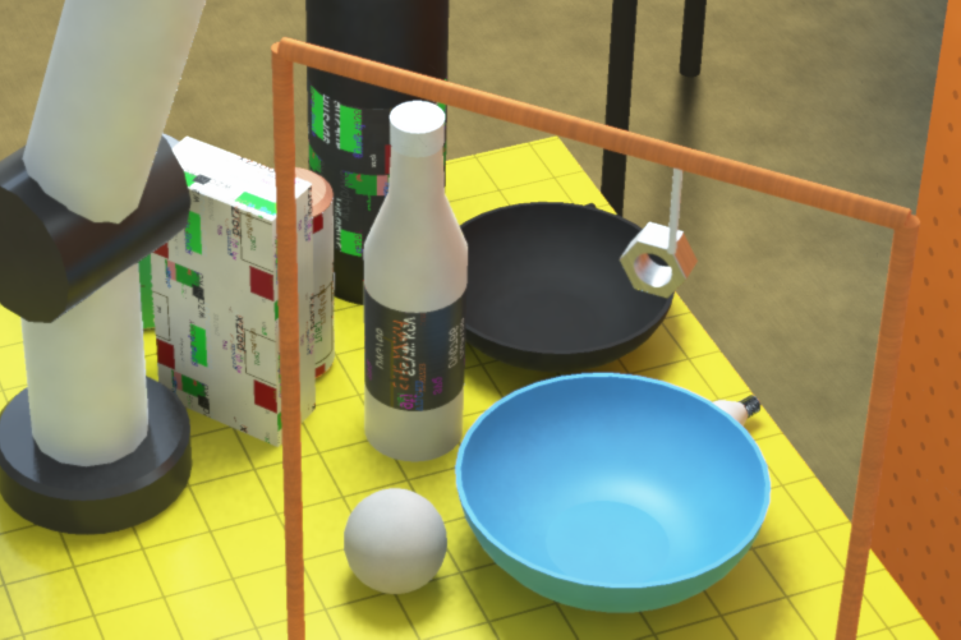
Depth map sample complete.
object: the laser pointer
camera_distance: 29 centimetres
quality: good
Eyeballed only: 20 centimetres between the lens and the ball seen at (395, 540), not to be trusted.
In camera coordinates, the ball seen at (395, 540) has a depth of 145 centimetres.
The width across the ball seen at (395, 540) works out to 5.7 centimetres.
